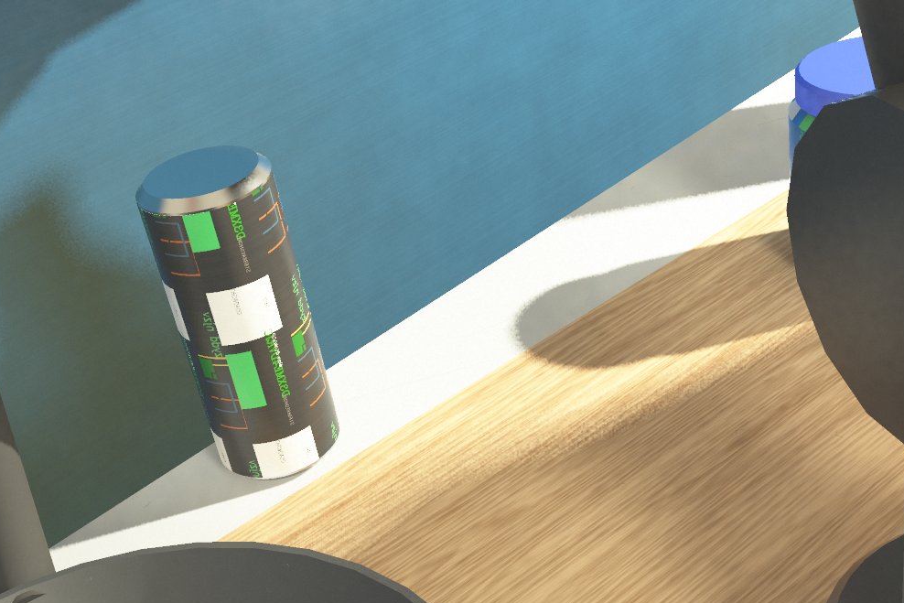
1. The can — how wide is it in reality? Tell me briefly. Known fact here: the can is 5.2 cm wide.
5.2 cm wide.
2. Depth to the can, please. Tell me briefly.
It's 49.8 cm away.
